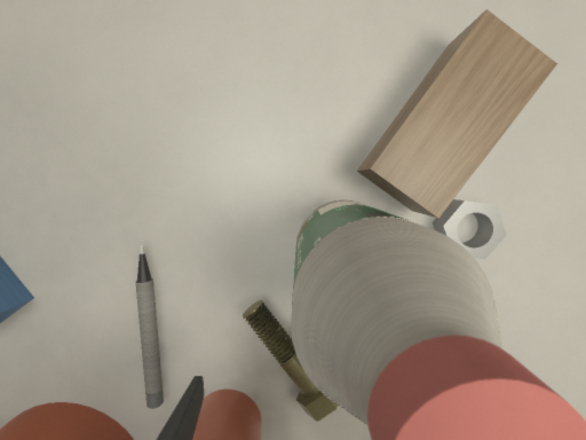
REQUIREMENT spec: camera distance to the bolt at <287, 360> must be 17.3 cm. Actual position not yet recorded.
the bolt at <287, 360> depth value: 20.3 cm
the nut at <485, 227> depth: 20.1 cm
